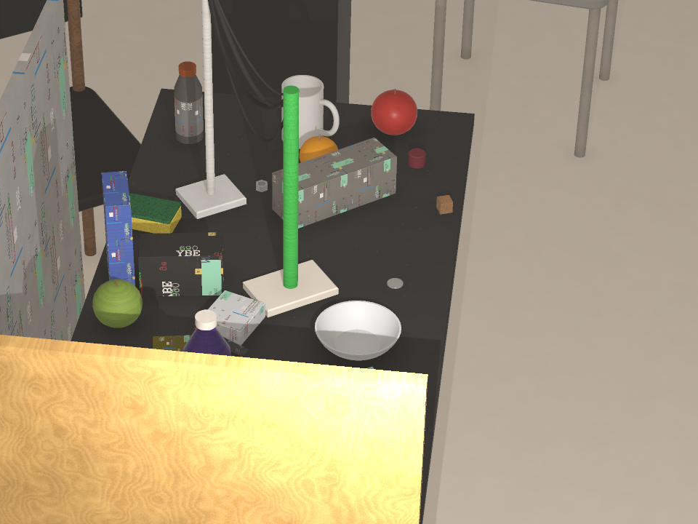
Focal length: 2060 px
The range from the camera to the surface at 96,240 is 4.91 metres.
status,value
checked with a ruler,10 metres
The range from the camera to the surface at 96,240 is 10 metres.
